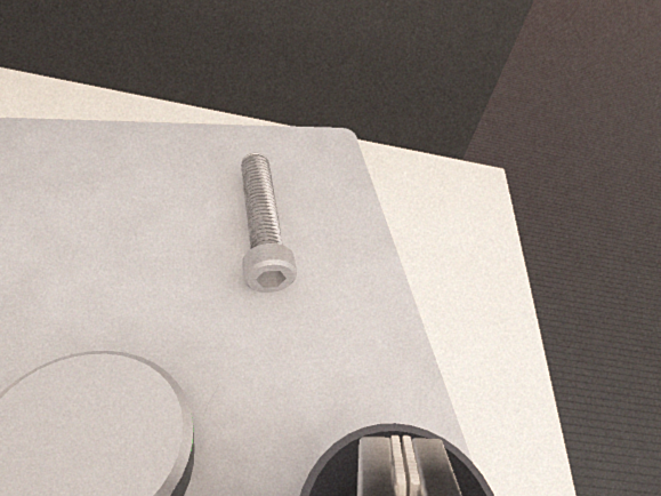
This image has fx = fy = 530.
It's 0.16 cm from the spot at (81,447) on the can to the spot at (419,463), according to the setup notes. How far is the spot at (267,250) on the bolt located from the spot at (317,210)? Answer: around 0.082 m
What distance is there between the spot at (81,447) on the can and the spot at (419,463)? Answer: It looks closer to 0.159 m, so I'd double-check that 0.16 cm.
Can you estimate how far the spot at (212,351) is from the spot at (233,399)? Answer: around 0.031 m
